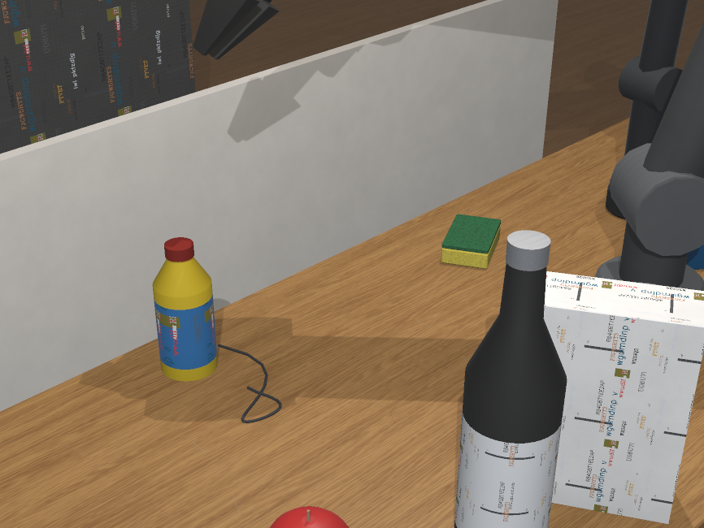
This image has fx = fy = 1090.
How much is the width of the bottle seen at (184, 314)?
Roughly 60 millimeters

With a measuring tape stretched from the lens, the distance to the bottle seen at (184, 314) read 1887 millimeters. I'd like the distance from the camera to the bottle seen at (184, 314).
1887 millimeters

